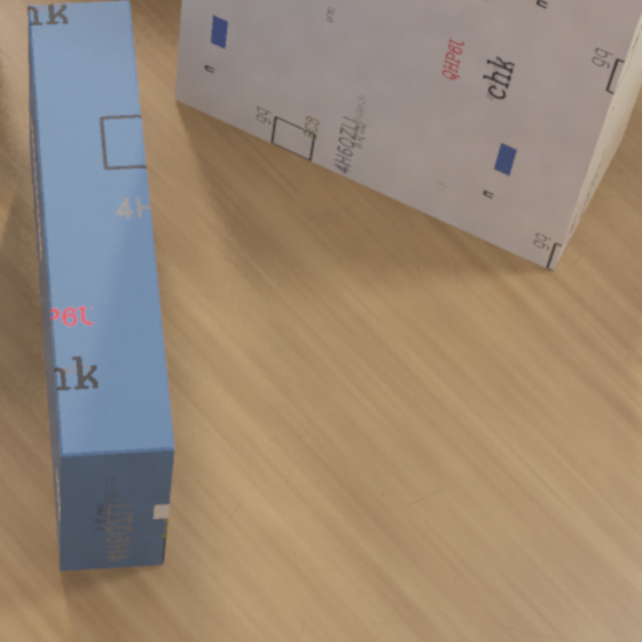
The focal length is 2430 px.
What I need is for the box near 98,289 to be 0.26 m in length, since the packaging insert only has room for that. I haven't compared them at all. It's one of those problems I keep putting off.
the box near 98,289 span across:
0.038 m
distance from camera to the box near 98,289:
0.78 m
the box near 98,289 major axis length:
0.193 m
